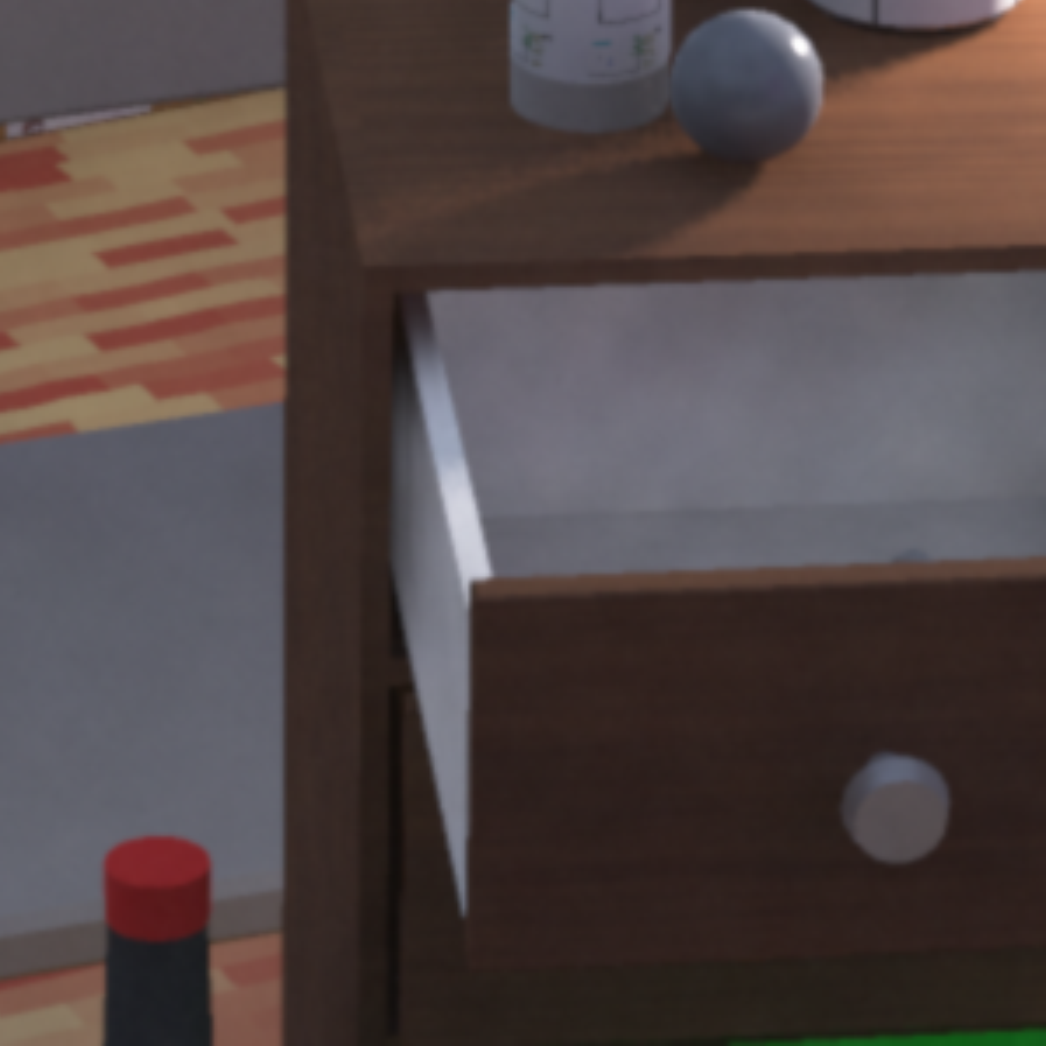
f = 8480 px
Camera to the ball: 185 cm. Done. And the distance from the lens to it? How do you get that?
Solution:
Depth = 185.0 cm (from the question)
No estimate is needed, so the answer is 185.0 cm.
